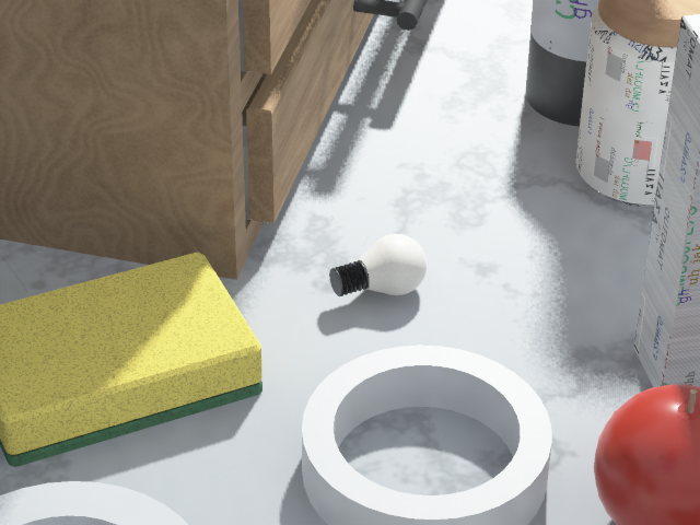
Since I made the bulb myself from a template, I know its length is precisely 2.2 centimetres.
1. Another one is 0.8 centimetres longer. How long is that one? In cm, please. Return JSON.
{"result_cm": 3}
